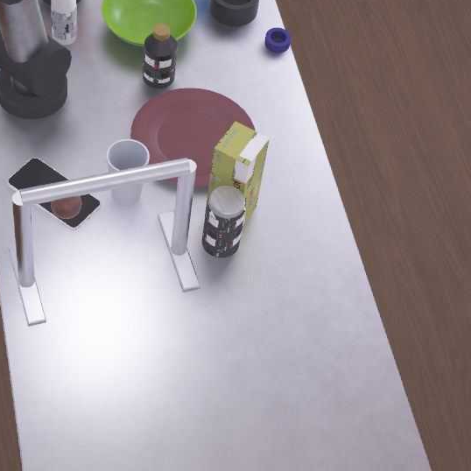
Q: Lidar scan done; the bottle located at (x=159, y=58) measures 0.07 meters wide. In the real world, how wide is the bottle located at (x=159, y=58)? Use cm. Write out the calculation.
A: True size ≈ 7.0 cm, as given
No estimate is needed, so the answer is 7.0 cm.
